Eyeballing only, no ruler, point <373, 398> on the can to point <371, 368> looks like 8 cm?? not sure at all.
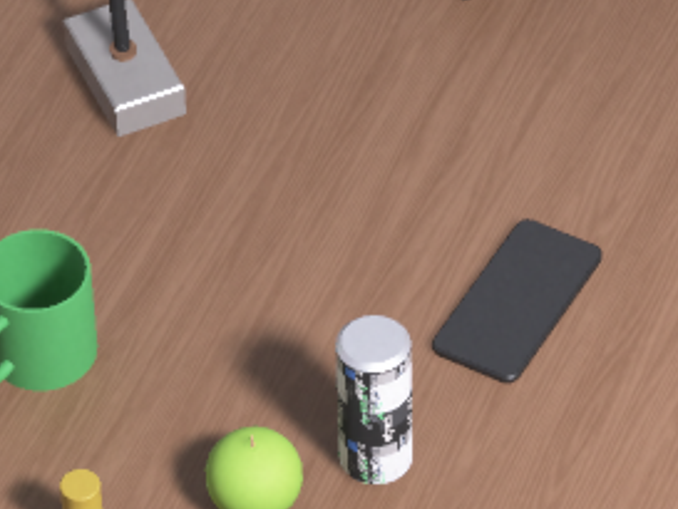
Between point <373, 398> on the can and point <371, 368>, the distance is 3 cm.
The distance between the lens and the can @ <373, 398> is 342 cm.
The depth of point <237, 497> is 344 cm.
